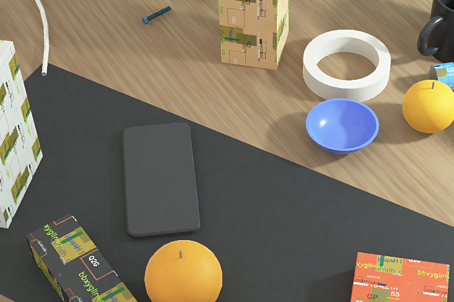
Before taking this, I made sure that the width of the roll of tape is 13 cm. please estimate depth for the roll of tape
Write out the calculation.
Physical size = 13.0 cm (given)
Opposite edges: (303, 62), (389, 67)
Size in pixels = √((389 - 303)² + (67 - 62)²) = 86 px
Focal length ≈ 990 px
Distance = focal length · physical size / size in pixels = 990 · 13.0 / 86 = 149.7 cm
